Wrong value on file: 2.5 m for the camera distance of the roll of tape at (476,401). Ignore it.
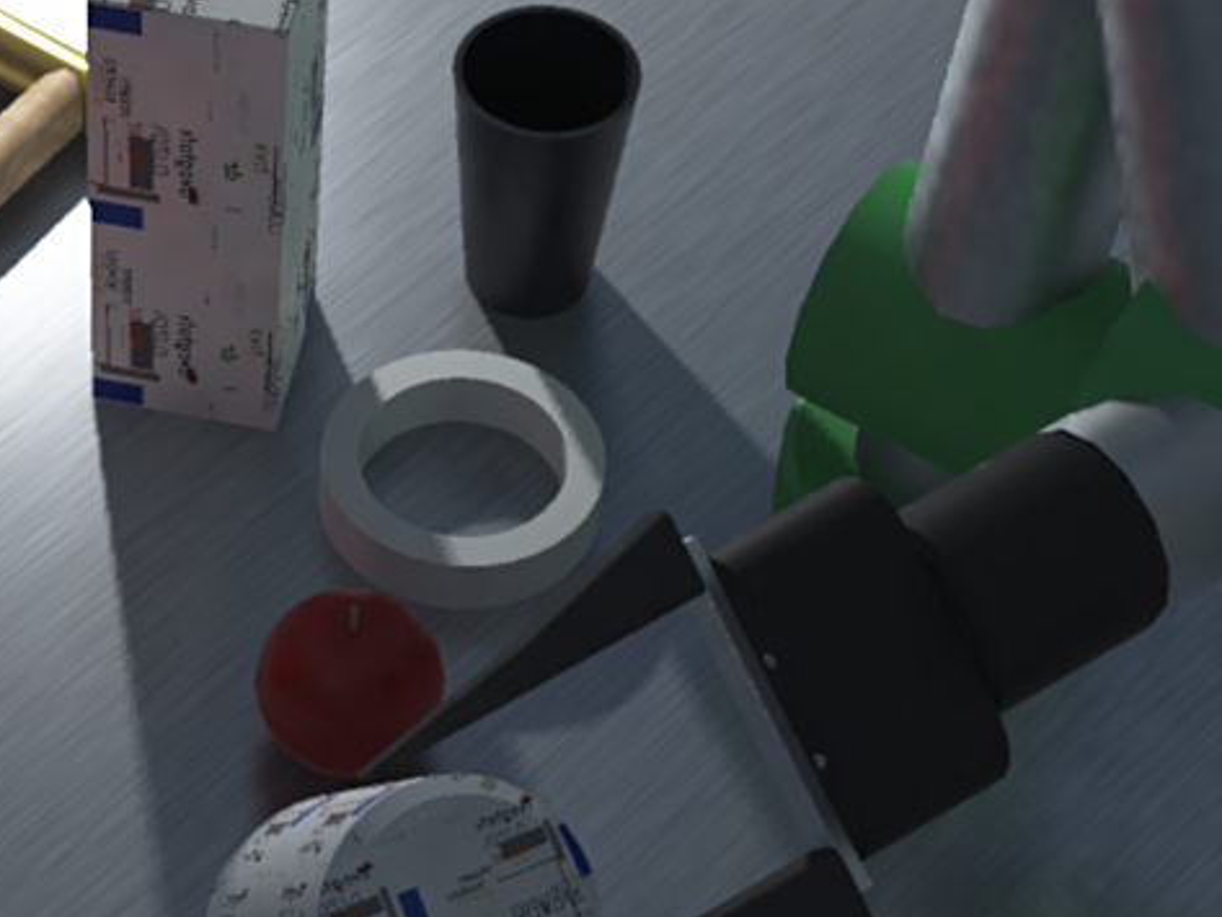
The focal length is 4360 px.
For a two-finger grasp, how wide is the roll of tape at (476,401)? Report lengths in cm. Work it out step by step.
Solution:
Distance from the camera ≈ 156.5 cm
Endpoints: (322, 471), (601, 488)
Apparent size = √((601 - 322)² + (488 - 471)²) = 280 px
Real size = distance from the camera · apparent size / focal length = 156.5 · 280 / 4360 = 10.1 cm
